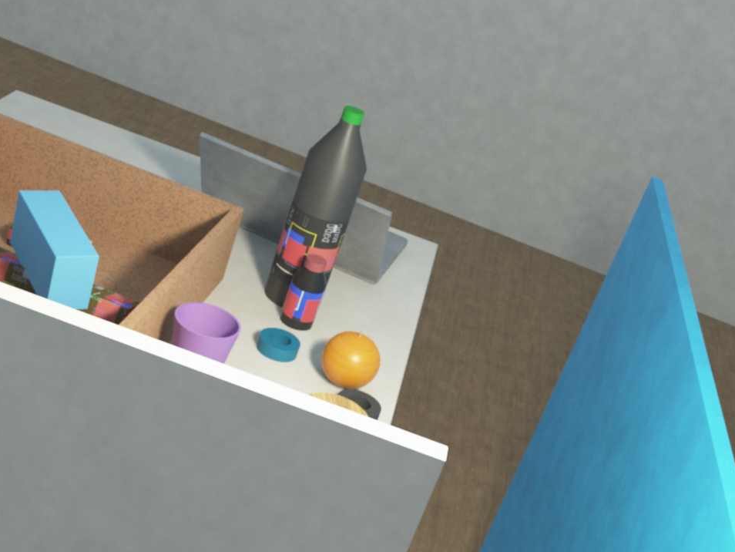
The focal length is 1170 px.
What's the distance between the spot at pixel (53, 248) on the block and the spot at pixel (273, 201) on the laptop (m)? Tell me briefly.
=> roughly 0.55 m
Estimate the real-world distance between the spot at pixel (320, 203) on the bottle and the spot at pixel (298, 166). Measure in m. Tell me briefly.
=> Roughly 3.06 m in a straight line.
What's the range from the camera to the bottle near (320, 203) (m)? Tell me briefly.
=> Around 1.67 m.
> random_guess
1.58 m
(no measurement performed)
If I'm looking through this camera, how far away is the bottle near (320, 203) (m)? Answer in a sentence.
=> The depth is 1.67 m.
